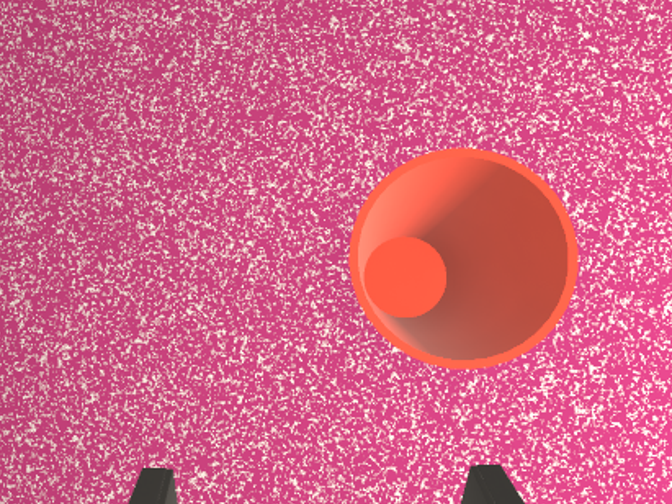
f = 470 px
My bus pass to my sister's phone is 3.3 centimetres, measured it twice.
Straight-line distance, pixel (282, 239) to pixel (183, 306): 7.1 centimetres.
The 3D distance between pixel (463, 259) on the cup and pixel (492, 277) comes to 3.2 centimetres.
